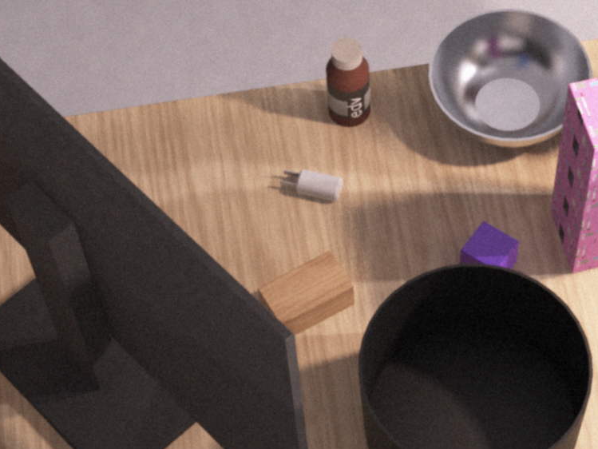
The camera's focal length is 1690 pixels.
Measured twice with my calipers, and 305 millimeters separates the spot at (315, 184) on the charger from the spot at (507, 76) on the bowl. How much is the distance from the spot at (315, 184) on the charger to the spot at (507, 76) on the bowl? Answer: I'll go with the given 305 millimeters.
